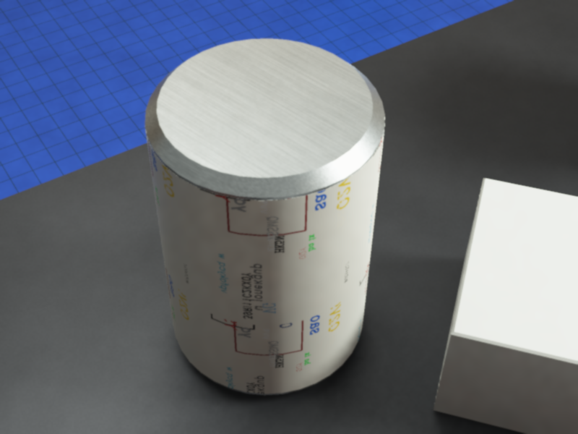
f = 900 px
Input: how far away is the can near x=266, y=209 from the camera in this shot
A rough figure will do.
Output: Depth: 26 cm.
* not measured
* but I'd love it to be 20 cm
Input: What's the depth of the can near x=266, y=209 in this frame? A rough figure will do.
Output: 26 cm from the camera.
